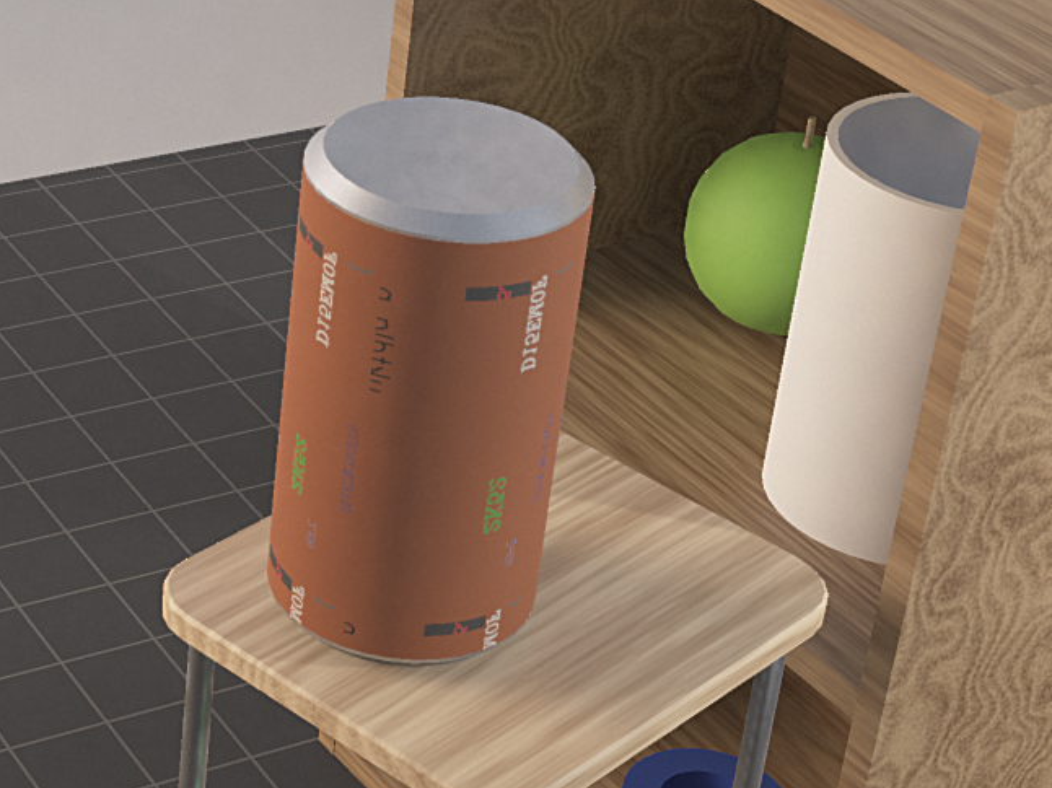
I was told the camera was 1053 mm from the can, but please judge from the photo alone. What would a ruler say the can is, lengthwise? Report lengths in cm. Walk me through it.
Distance from the camera ≈ 68.1 cm
Edges: (405, 664), (455, 100)
Span in pixels = √((455 − 405)² + (664 − 100)²) = 566 px
Focal length ≈ 2910 px
Real span = distance from the camera × span in pixels ÷ focal length = 68.1 × 566 ÷ 2910 = 13.2 cm
